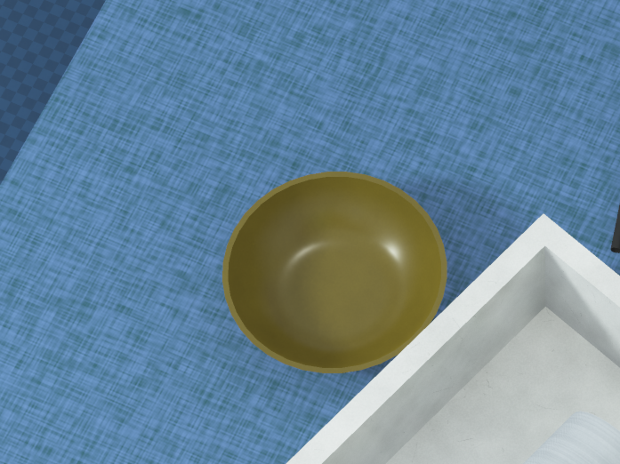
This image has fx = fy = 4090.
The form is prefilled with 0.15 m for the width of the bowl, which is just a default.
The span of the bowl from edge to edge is 0.12 m.
